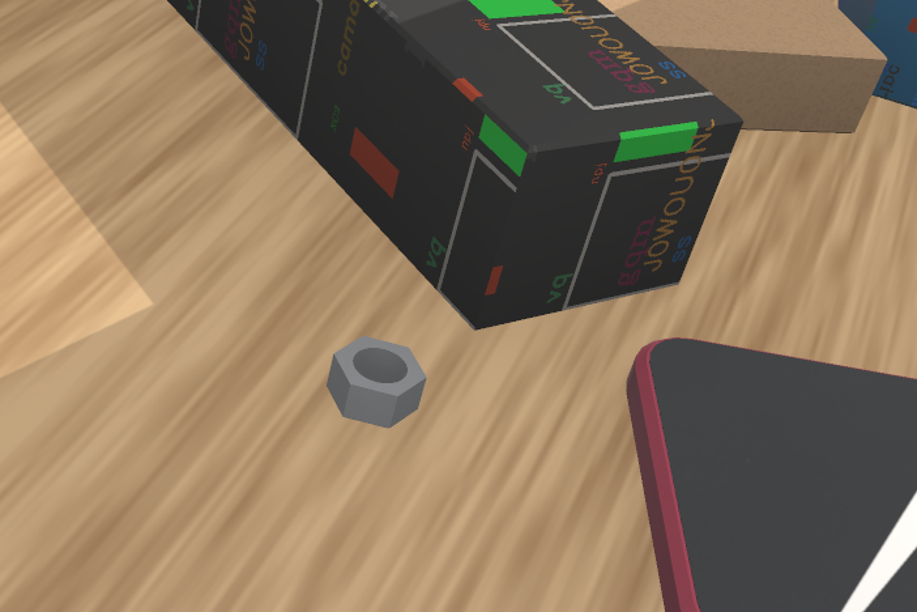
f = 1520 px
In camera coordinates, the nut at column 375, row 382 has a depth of 231 mm.
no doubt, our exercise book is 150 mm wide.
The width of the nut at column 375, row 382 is 14 mm.
